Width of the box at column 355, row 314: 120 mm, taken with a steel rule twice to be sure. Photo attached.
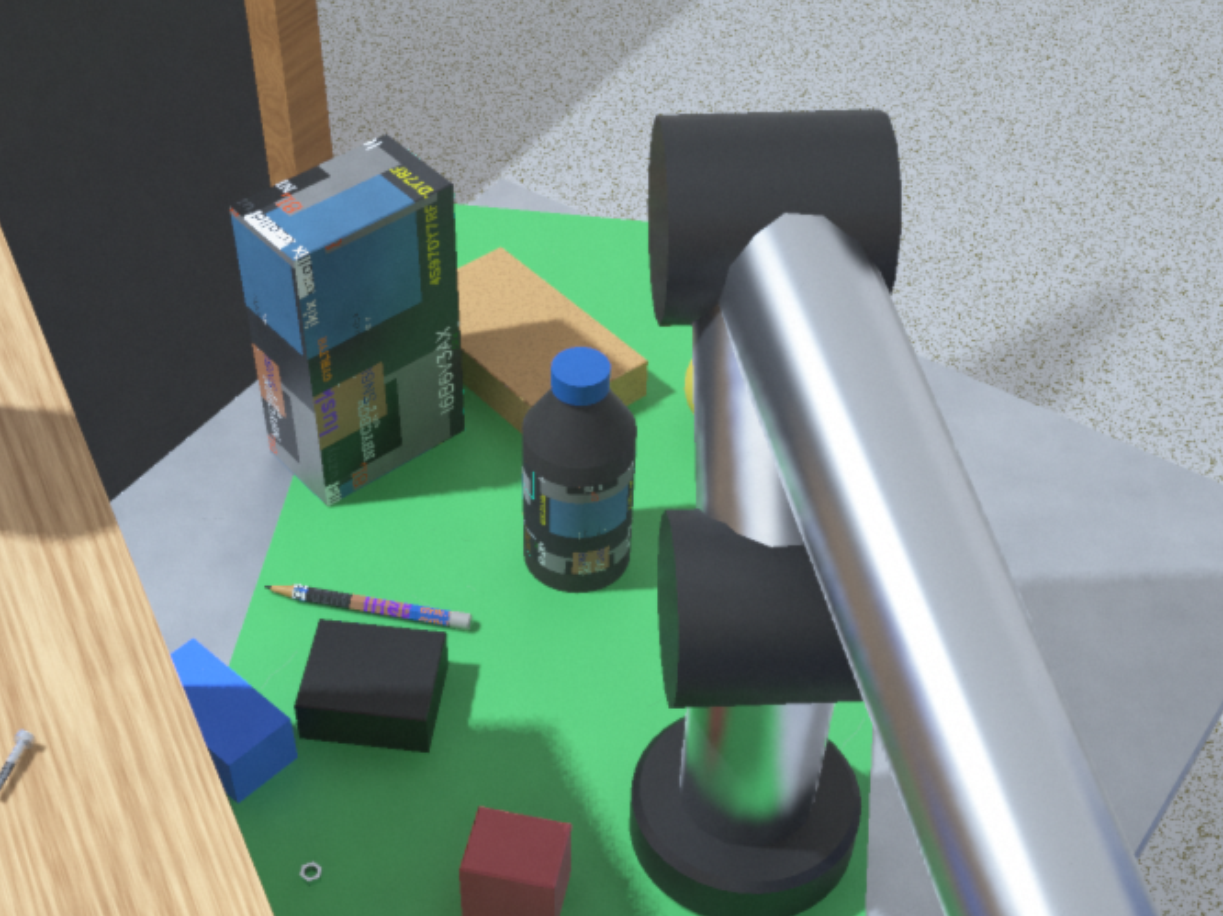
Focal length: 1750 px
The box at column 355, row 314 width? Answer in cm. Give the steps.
Physical size = 12.0 cm, as given
No estimate is needed, so the answer is 12.0 cm.
